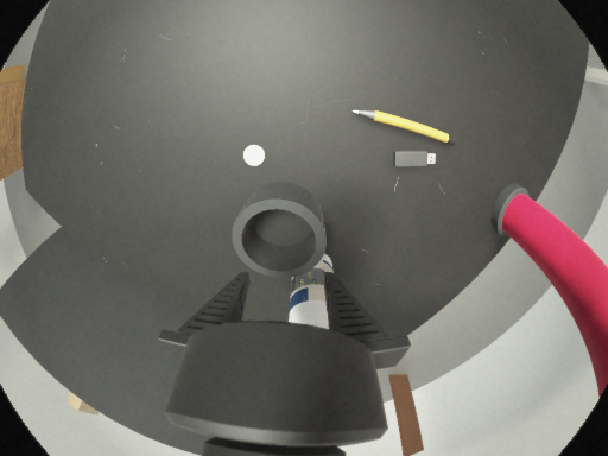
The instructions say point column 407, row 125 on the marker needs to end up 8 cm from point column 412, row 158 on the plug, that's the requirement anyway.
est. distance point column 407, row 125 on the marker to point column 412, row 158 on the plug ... 3.8 cm
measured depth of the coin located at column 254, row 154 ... 21 cm
